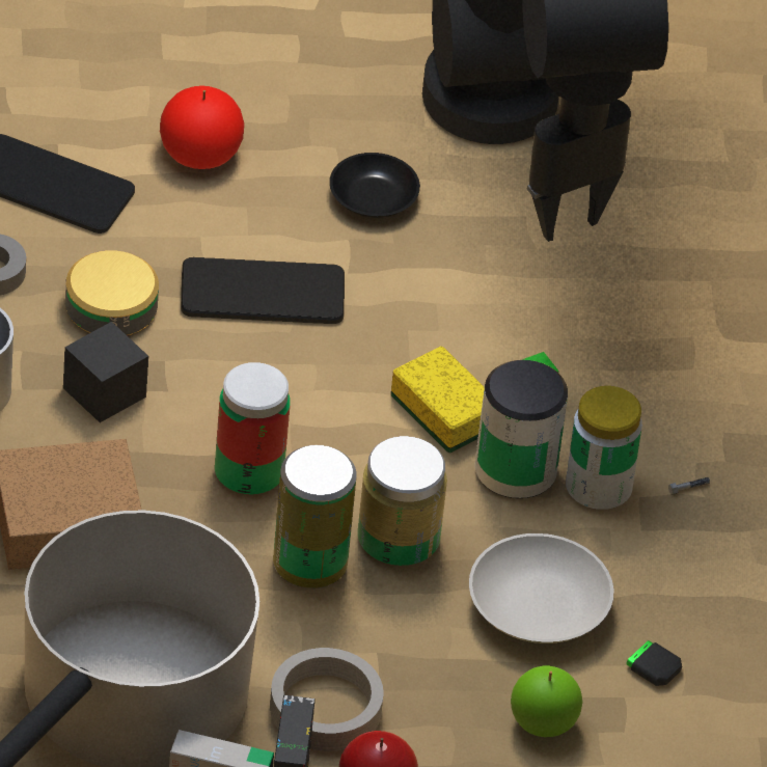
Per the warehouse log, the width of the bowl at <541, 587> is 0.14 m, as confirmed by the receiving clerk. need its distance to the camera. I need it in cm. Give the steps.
True span = 14.0 cm (as stated)
Opposite edges: (469, 588), (612, 588)
Span in pixels = 612 - 469 = 143 px
Focal length ~ 5760 px
Depth = focal length * true span / span in pixels = 5760 * 14.0 / 143 = 563.9 cm
